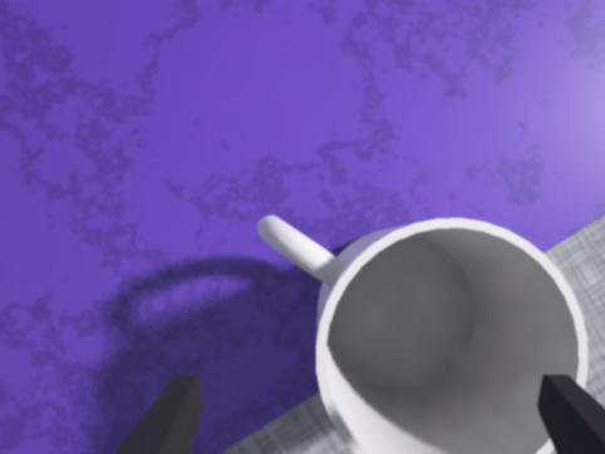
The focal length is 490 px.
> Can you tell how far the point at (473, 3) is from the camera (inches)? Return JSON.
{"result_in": 10.4}
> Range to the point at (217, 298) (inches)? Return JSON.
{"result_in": 10.4}
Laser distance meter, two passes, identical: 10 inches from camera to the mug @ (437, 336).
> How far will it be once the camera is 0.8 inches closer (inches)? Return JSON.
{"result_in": 9.2}
